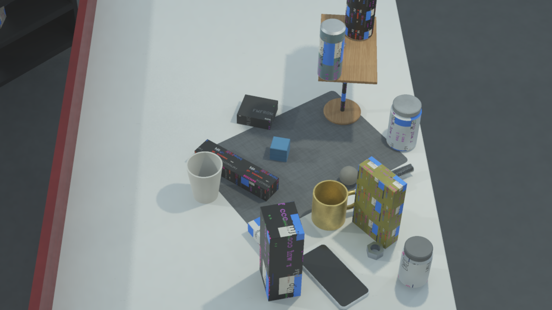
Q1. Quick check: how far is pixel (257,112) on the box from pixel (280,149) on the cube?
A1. 0.14 m.

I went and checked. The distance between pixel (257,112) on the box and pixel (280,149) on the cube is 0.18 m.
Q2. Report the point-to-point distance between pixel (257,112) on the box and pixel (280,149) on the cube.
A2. 0.18 m.

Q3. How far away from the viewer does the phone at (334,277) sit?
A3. 2.6 m.

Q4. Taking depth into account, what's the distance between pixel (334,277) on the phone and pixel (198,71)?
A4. 0.92 m.

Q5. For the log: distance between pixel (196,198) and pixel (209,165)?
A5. 0.1 m.

